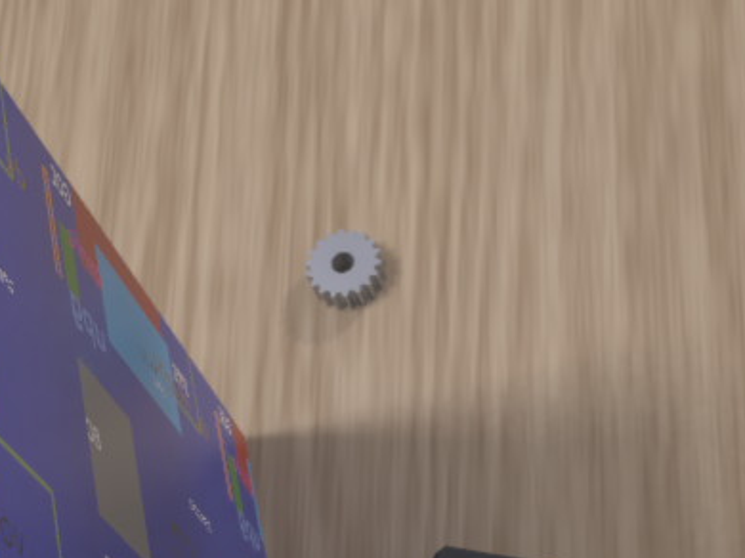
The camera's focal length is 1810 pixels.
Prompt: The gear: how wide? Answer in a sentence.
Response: It's about 0.03 metres across.

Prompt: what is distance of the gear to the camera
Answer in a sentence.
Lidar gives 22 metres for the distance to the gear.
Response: I think there's been a mix-up: it looks like 0.7 metres, not 22 metres.

